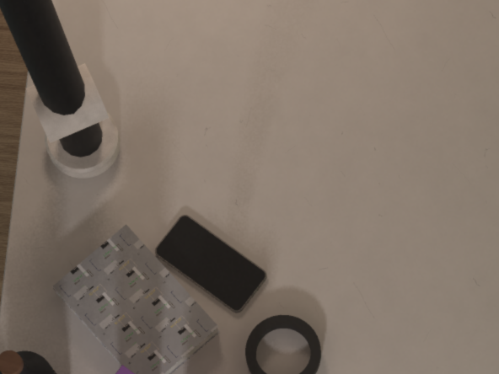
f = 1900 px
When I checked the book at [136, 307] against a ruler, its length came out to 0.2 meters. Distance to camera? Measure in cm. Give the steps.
True span ≈ 20.0 cm (given)
Edges: (88, 255), (184, 362)
Apparent span = sqrt((184 - 88)^2 + (362 - 255)^2) = 144 px
Distance = focal length * true span / apparent span = 1900 * 20.0 / 144 = 263.9 cm
